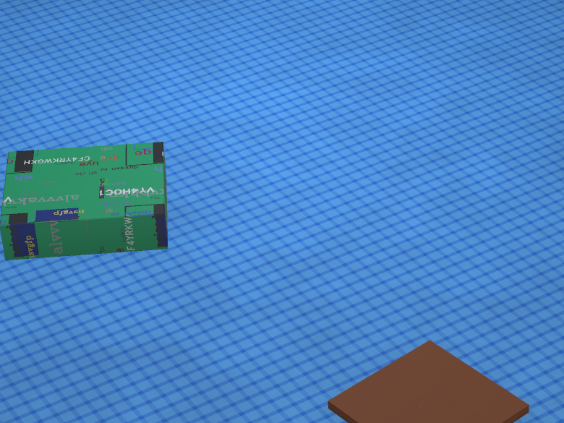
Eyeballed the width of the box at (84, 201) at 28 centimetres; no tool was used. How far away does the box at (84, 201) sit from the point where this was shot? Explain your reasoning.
True span ≈ 13.3 cm
Edge pixels: (1, 206), (166, 195)
Apparent span = √((166 - 1)² + (206 - 195)²) = 165 px
Focal length ≈ 1690 px
Distance from the camera = focal length · true span / apparent span = 1690 · 13.3 / 165 = 136.2 cm
